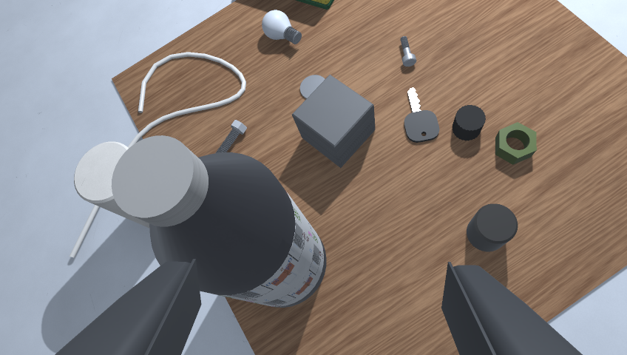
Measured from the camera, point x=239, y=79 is 39 cm away.
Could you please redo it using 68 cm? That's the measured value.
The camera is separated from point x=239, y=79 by 68 cm.
